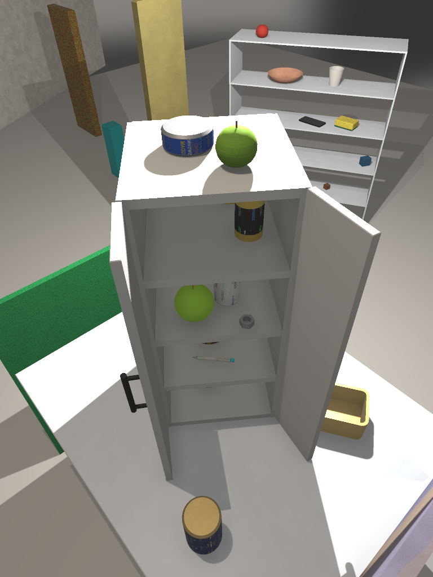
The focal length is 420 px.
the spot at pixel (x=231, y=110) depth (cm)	242
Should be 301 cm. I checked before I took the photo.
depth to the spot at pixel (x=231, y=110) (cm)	301
